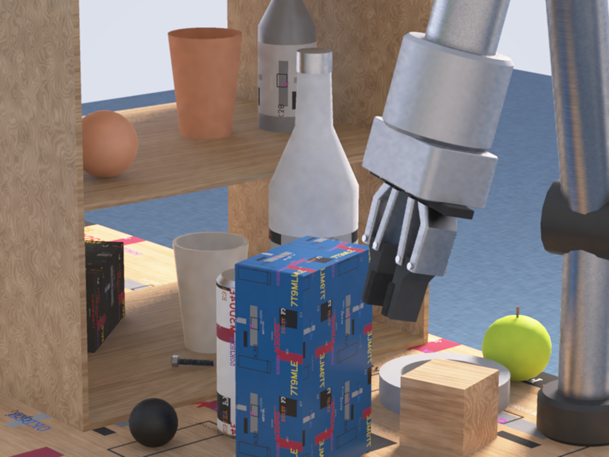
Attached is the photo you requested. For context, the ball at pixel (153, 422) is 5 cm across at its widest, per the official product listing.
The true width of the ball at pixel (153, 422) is 5 cm.
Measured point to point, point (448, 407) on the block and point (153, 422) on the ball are 30 cm apart.
